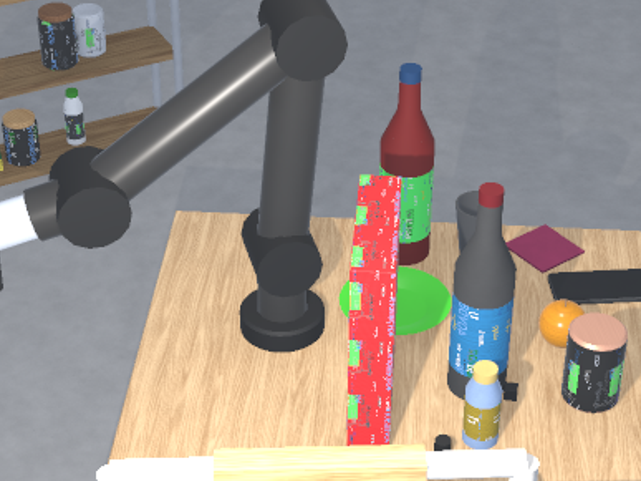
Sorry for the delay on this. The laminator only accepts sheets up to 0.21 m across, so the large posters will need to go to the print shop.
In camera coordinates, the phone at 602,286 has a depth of 2.11 m.
